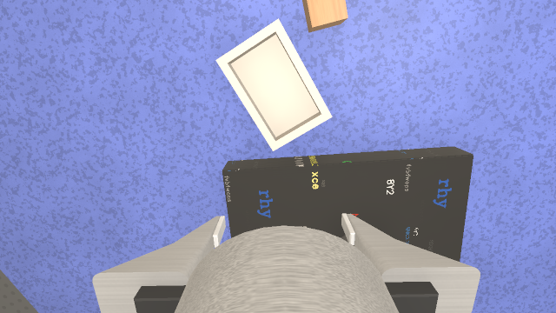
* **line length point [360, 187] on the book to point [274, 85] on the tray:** 13.5 centimeters
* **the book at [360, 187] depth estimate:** 28.3 centimeters
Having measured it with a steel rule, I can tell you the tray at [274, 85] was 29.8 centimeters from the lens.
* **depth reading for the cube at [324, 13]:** 25.1 centimeters
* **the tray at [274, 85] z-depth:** 29.8 centimeters
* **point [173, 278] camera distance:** 9.2 centimeters
